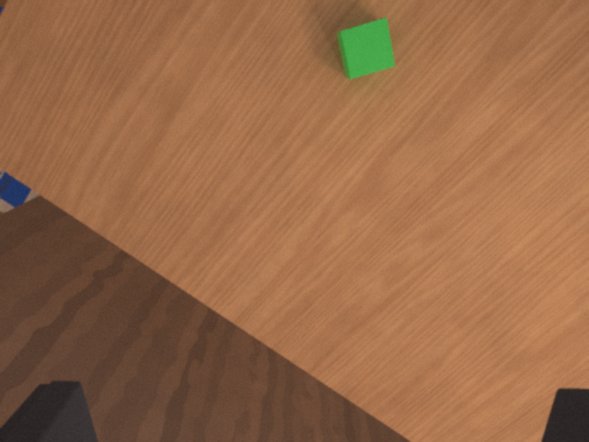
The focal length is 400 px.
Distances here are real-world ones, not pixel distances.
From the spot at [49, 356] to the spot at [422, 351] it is 46.1 centimeters.
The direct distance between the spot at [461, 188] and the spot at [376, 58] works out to 15.1 centimeters.
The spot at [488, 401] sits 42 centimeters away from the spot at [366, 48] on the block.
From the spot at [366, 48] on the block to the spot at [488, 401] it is 42 centimeters.
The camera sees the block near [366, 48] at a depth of 30.1 centimeters.
